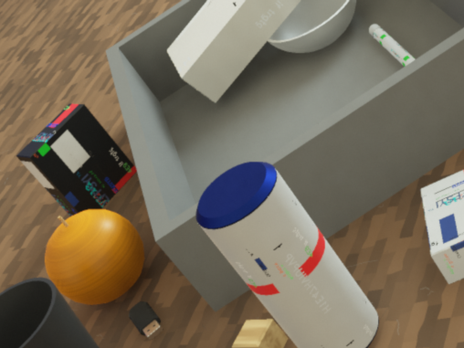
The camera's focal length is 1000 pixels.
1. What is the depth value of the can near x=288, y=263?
0.565 meters
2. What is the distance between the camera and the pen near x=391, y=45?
0.867 meters
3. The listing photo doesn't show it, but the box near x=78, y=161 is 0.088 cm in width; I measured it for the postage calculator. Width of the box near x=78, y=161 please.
0.088 cm can't be right. It looks like about 0.088 meters.
